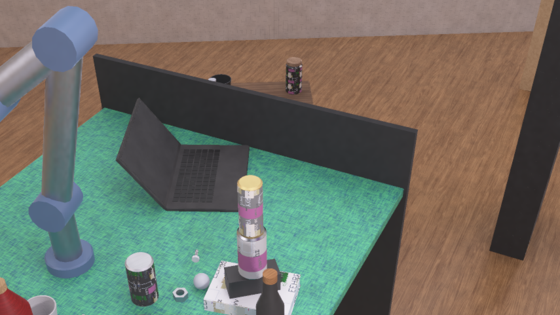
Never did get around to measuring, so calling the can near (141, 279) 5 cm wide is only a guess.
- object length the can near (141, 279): 13 cm
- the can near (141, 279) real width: 6 cm
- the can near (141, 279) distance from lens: 160 cm
